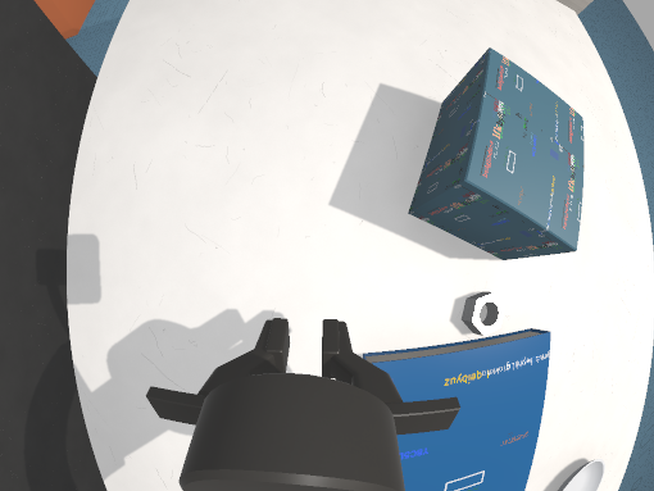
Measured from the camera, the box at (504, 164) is 0.13 m away.
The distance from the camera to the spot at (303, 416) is 0.07 m.
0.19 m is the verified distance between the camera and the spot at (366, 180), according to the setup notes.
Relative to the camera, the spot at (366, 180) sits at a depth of 0.19 m.
